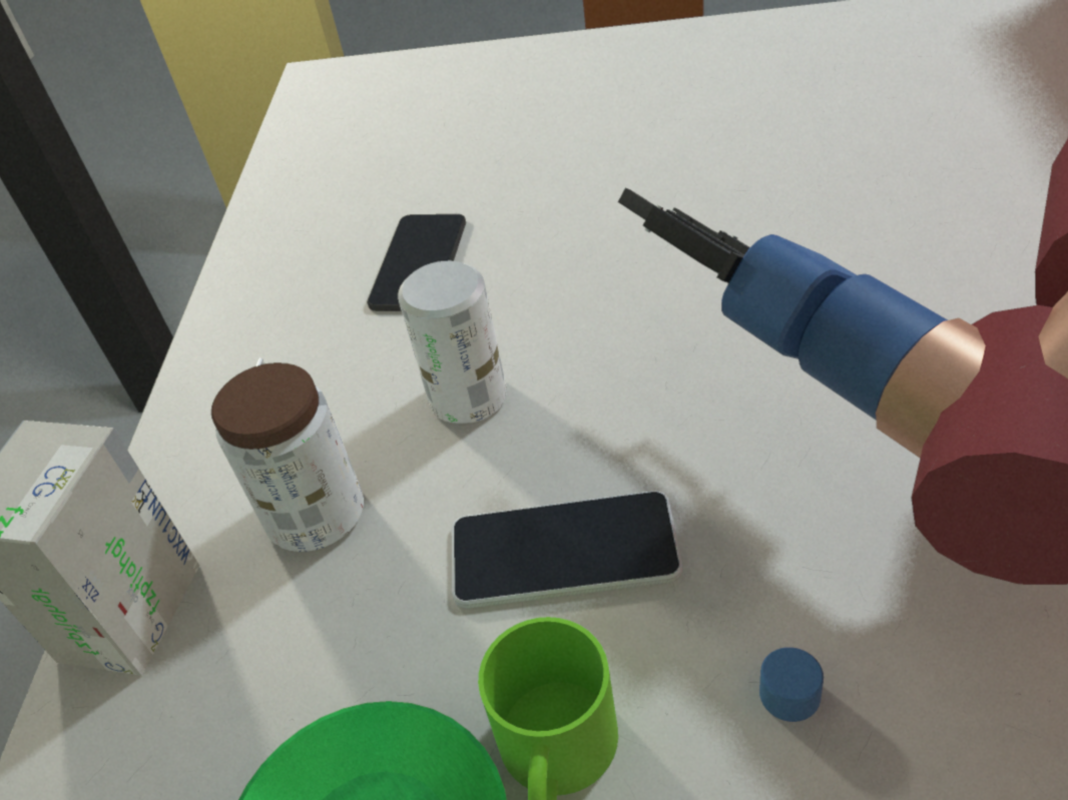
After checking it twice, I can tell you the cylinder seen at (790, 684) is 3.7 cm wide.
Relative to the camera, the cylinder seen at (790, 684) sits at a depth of 60.5 cm.
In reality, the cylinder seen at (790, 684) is 3.7 cm wide.
